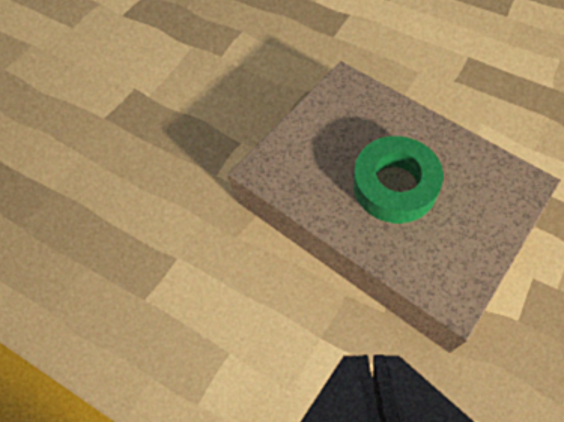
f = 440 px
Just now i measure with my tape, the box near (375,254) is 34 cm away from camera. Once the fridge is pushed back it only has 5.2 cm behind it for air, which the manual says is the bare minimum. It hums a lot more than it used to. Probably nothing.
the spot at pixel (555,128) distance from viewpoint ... 44 cm
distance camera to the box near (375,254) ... 34 cm
